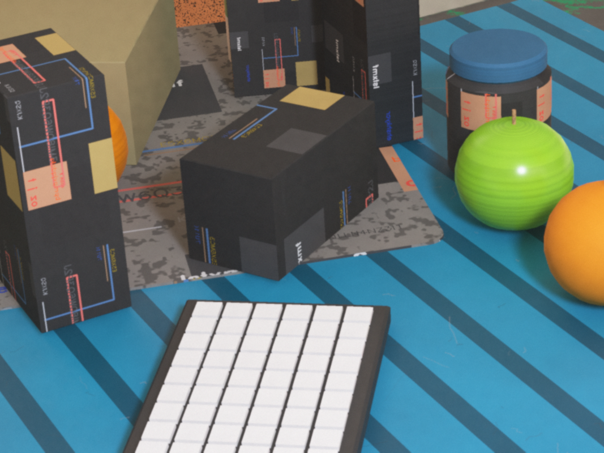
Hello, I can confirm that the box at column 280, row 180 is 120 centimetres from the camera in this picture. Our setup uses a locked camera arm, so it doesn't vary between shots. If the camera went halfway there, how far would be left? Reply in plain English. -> It works out to 60 centimetres.
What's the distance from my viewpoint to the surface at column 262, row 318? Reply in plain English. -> The depth is 115.7 centimetres.
